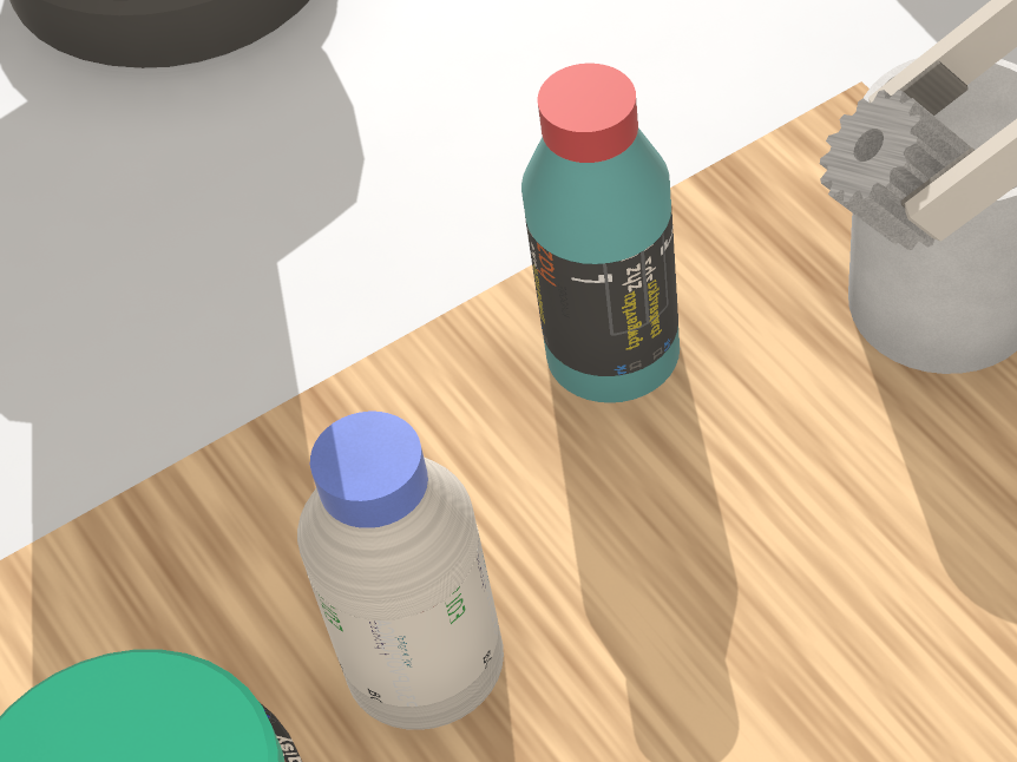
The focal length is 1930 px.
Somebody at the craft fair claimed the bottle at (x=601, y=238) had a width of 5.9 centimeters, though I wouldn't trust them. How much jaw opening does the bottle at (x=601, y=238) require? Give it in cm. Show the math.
Distance from the camera ≈ 61.7 cm
Edge pixels: (528, 238), (672, 227)
Size in the image = √((672 − 528)² + (238 − 227)²) = 144 px
Actual size = distance from the camera × size in the image / focal length = 61.7 × 144 / 1930 = 4.6 cm
